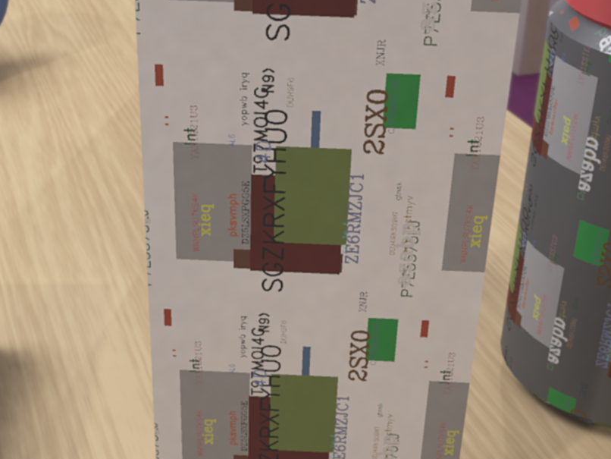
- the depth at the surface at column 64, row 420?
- About 36.4 cm
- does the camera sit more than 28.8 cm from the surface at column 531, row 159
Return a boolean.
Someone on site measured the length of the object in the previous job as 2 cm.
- True
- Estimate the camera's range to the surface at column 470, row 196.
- About 26.6 cm
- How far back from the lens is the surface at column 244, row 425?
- About 30.3 cm
